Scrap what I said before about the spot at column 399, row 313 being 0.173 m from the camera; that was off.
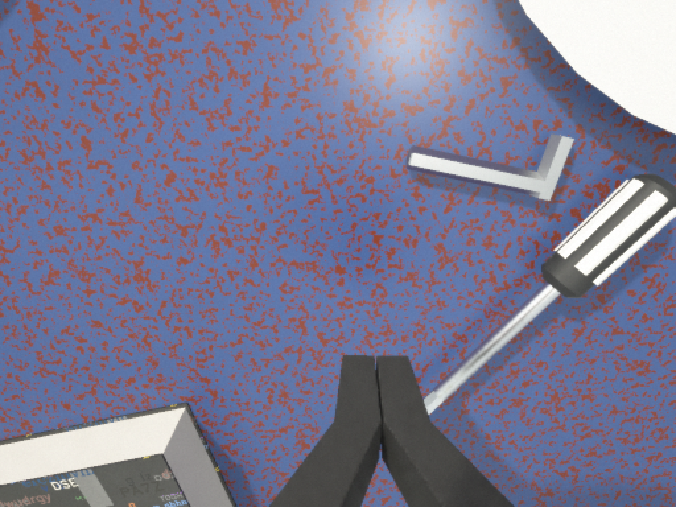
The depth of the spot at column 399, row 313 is 0.171 m.
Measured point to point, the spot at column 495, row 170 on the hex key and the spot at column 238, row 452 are 0.165 m apart.
